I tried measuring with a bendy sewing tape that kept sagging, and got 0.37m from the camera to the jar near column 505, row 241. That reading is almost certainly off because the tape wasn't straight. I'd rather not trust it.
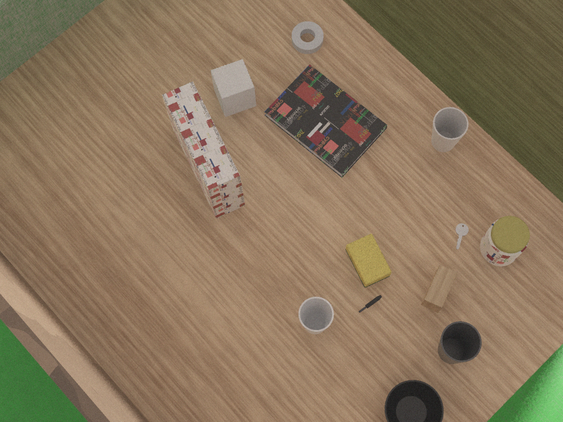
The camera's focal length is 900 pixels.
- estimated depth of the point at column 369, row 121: 1.84m
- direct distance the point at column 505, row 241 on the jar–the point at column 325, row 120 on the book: 0.44m
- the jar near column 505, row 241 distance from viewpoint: 1.67m
